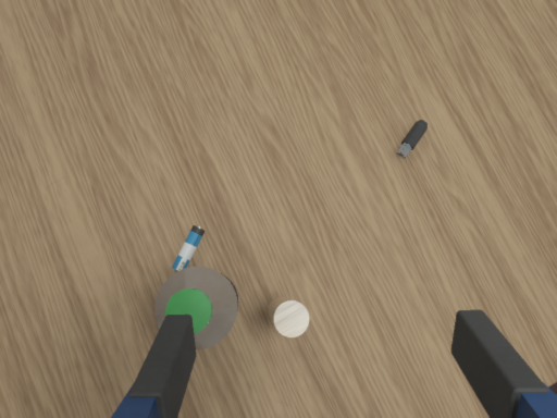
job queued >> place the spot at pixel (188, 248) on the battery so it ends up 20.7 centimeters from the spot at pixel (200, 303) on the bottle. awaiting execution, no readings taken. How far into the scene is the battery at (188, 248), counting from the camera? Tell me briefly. 41.1 centimeters or so.
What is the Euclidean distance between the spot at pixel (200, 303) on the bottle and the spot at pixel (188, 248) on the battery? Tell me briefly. About 15.5 centimeters, straight-line.
